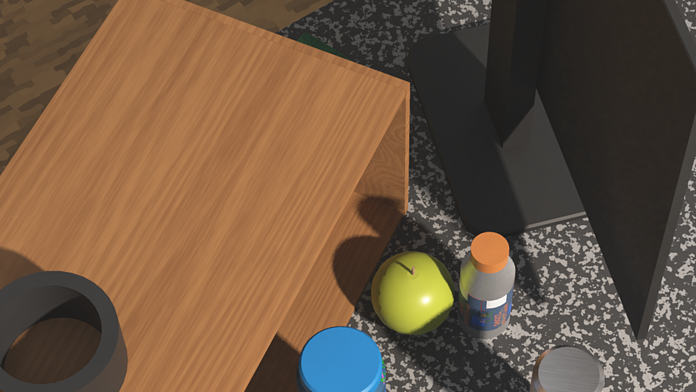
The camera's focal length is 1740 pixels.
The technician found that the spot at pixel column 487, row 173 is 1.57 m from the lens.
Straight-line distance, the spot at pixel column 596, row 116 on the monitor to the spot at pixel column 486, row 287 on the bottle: 0.17 m.
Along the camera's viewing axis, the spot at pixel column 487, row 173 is 1.57 m out.
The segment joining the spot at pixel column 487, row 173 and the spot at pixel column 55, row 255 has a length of 0.43 m.
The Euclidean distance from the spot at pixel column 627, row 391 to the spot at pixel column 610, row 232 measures 0.16 m.
